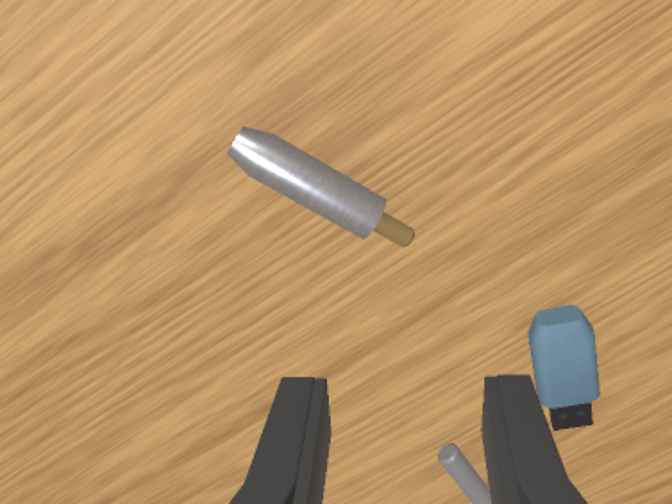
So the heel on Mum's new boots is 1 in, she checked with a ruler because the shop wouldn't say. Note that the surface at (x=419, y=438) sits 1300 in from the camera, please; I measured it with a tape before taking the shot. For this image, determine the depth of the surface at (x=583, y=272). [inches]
6 in or so.
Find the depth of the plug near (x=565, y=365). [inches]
Around 7 in.
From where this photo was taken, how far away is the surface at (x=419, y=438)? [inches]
That 1300 in doesn't fit this picture. I'd estimate 8 in.
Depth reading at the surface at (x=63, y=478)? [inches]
9 in from the camera.
